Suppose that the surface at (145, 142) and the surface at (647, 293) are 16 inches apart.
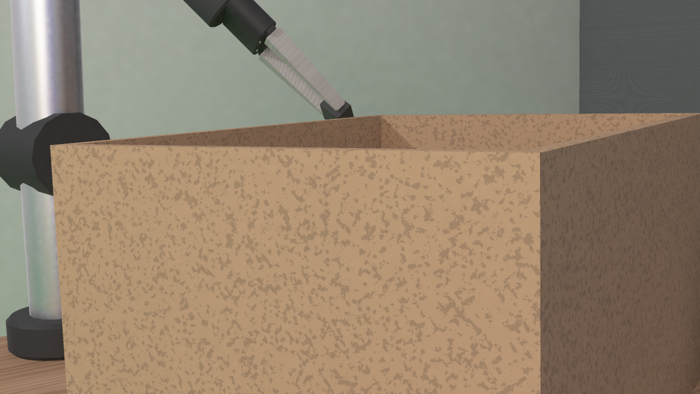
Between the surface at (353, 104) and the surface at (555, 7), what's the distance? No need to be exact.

approximately 58 inches

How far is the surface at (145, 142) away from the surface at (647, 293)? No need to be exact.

16 inches

